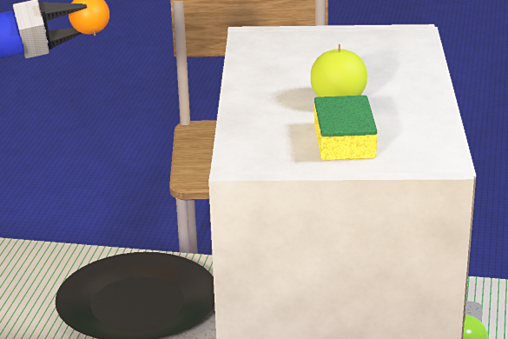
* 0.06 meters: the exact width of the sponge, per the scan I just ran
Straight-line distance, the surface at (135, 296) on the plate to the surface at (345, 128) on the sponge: 0.57 meters.
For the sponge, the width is 0.06 meters.
